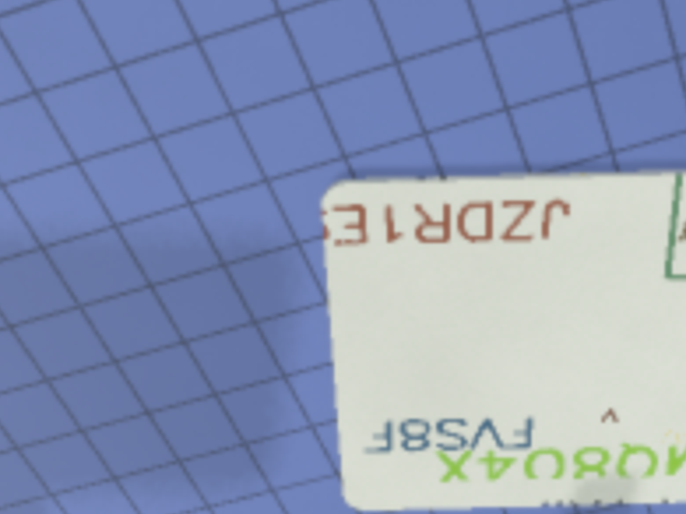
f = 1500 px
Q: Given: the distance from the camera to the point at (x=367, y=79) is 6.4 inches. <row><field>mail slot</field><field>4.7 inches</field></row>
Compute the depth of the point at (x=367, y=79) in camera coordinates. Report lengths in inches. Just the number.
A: 6.4
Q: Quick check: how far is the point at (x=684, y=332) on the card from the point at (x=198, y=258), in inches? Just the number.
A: 2.4
